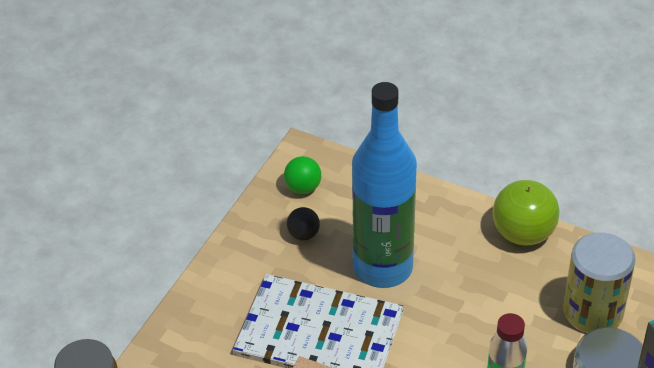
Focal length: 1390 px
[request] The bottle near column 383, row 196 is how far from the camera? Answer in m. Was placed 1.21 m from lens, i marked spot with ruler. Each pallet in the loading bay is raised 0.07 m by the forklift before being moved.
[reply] 1.21 m
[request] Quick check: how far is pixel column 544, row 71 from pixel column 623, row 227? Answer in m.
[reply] 0.37 m
